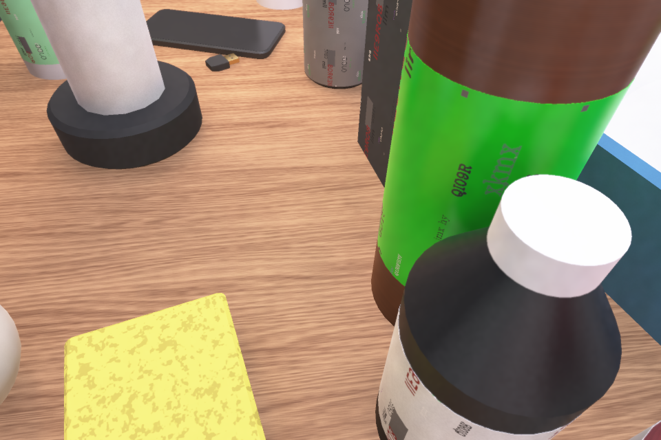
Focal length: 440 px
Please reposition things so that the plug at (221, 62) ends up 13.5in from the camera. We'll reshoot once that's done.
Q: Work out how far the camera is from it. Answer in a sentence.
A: The z-distance from the camera to the plug at (221, 62) is 16.8in.
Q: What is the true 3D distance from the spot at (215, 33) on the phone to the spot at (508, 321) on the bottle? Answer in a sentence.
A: Measured point to point, the spot at (215, 33) on the phone and the spot at (508, 321) on the bottle are 17.6in apart.
